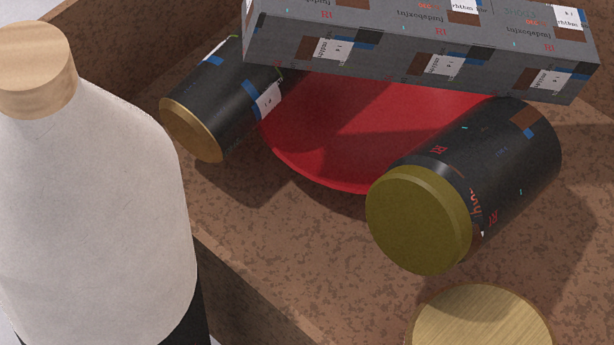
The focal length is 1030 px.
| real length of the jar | 123 mm |
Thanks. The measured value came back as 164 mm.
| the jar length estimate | 164 mm |
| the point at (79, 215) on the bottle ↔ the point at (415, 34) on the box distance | 341 mm |
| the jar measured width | 84 mm |
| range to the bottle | 486 mm |
